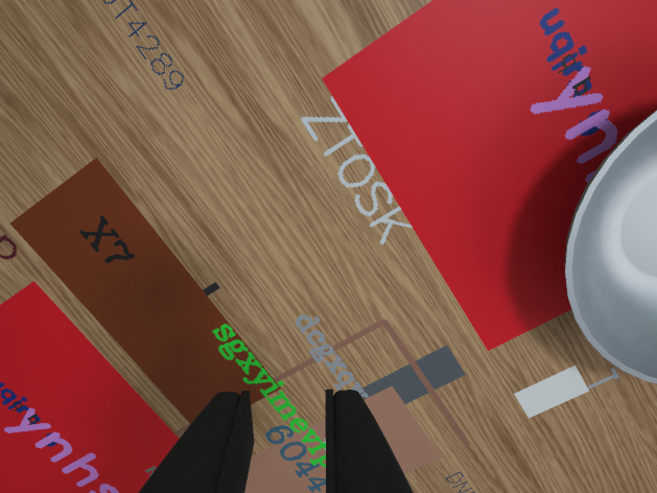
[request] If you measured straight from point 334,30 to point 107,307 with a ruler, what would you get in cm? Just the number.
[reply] 20.9
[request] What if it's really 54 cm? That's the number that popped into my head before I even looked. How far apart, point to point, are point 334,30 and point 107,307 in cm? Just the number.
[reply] 20.9
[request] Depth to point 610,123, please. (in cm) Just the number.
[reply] 22
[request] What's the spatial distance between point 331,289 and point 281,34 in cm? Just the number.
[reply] 14
